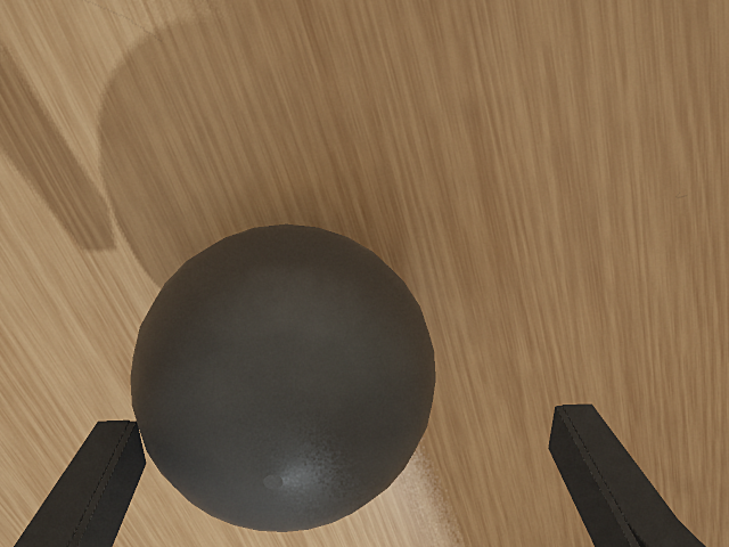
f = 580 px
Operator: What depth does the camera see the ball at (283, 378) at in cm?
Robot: 8.4 centimeters
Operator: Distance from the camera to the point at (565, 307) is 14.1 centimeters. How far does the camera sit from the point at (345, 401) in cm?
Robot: 8.6 centimeters
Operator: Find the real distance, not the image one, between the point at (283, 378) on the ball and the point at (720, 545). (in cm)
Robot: 17.1 centimeters
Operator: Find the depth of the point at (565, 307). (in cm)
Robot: 14.1 centimeters
